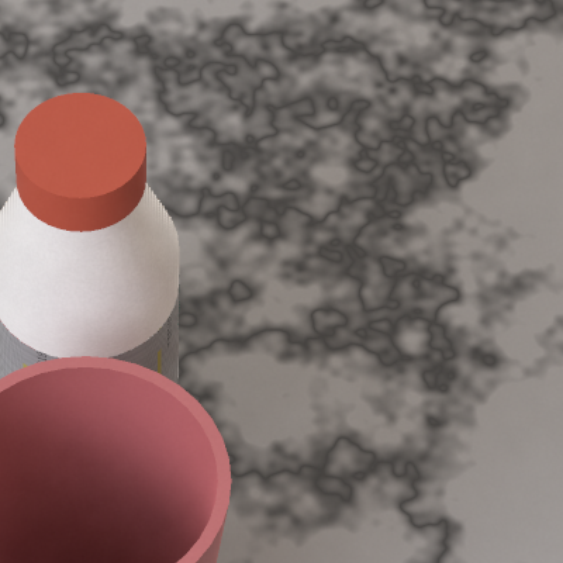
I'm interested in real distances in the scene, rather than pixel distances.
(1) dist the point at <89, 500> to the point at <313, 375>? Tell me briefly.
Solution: Close to 11.1 centimeters.
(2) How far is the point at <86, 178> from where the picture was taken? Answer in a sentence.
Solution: It's about 82 centimeters away.
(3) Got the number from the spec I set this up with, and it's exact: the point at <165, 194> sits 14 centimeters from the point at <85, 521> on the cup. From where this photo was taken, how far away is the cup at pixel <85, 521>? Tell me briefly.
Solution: Depth: 83.9 centimeters.
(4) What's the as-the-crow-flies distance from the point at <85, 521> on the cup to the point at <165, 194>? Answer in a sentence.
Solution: I'll go with the given 14 centimeters.
